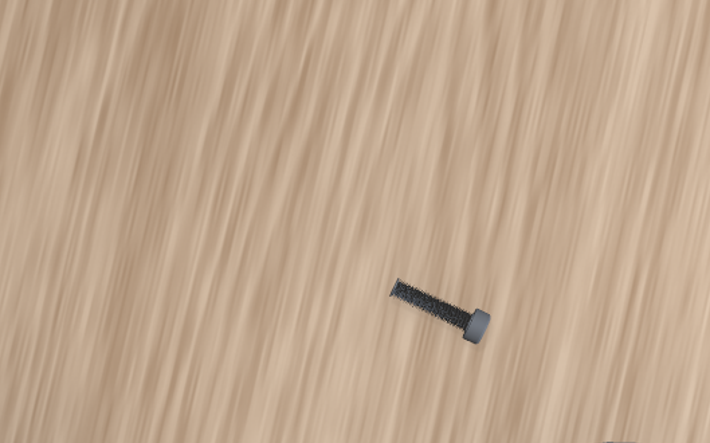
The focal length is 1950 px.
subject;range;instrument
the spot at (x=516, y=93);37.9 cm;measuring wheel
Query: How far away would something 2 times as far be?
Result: 75.8 cm.
